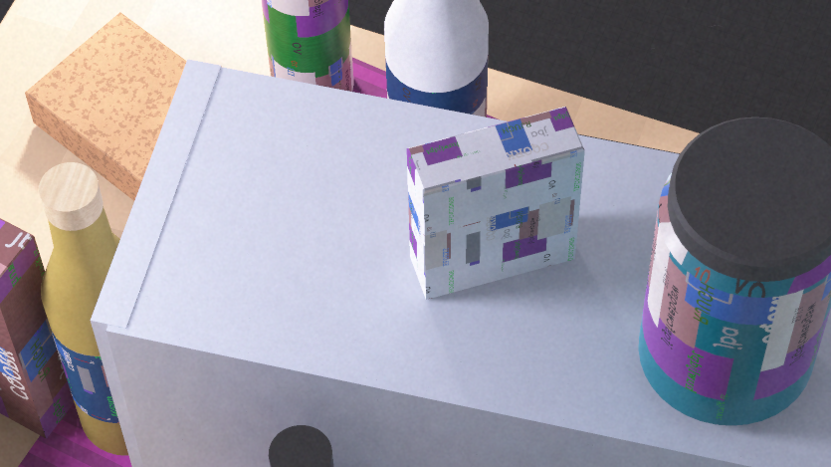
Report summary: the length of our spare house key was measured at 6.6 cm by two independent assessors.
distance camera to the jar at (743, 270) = 87.8 cm
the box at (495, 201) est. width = 8.2 cm
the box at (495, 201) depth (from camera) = 97.2 cm
